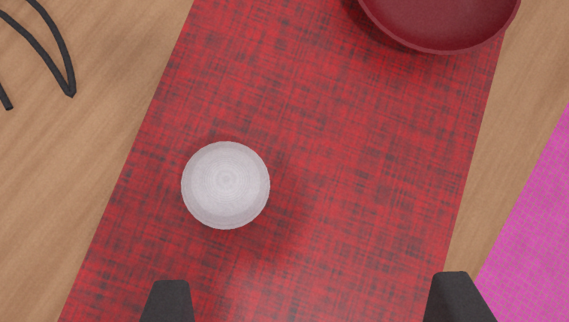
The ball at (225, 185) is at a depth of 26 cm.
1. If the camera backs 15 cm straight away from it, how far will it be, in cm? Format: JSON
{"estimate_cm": 41}
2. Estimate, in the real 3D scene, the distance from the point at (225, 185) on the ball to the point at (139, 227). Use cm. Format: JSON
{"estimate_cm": 8.1}
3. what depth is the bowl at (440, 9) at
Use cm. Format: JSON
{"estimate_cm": 35.3}
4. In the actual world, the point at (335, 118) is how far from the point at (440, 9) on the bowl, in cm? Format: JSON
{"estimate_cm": 12}
